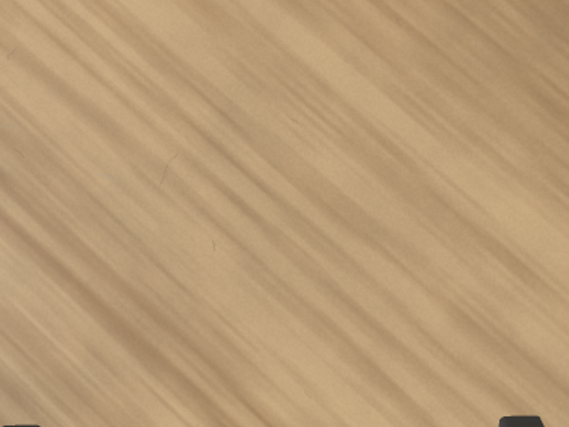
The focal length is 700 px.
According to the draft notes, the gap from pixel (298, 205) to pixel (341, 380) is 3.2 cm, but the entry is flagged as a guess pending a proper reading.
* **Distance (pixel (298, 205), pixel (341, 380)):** 5.2 cm
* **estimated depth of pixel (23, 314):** 22.2 cm
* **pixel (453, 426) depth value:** 19.7 cm
